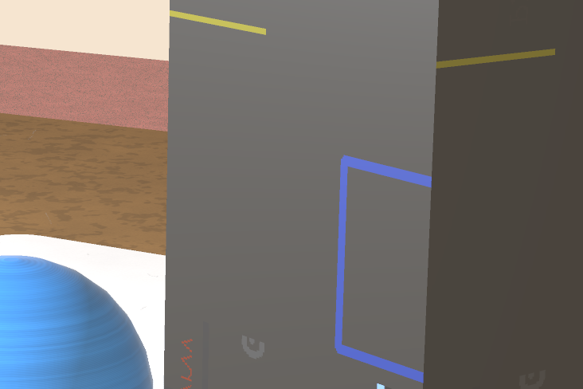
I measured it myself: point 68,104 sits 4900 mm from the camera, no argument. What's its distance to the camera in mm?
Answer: 4900 mm
